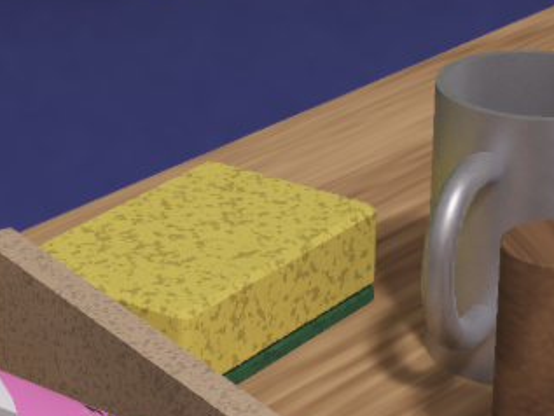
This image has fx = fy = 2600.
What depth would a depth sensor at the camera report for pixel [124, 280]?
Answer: 812 mm
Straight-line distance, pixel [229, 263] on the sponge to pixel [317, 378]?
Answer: 46 mm
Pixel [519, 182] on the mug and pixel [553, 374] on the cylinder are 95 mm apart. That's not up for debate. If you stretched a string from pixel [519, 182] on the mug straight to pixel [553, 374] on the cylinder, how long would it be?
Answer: 95 mm
